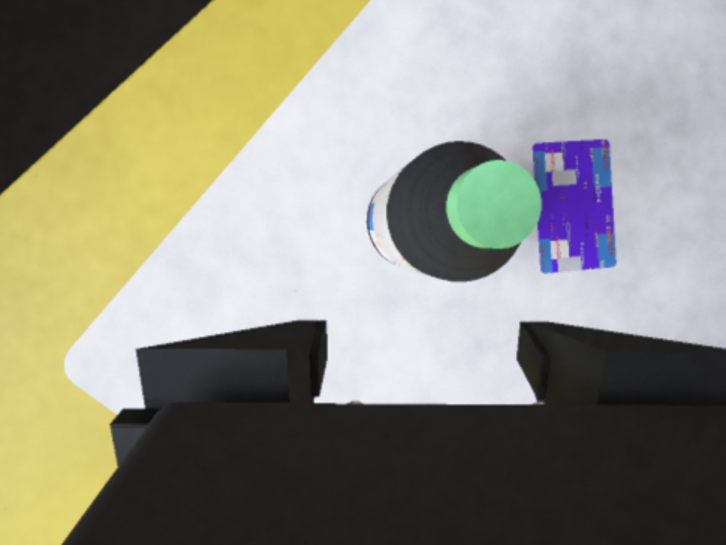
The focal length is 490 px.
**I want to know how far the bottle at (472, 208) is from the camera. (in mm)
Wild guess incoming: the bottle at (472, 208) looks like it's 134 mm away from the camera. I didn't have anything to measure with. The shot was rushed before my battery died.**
164

